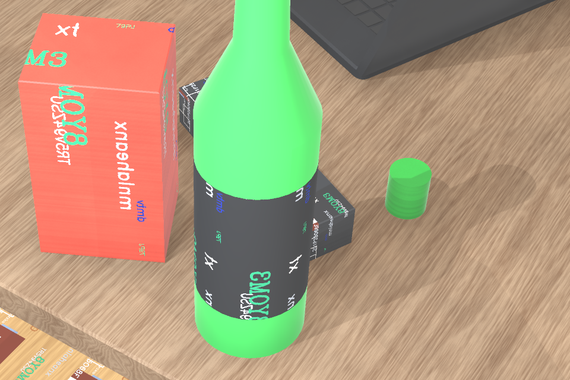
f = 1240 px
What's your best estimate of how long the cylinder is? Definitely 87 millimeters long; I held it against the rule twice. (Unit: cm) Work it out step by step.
Real size = 8.7 cm, as given
So the length is 8.7 cm.
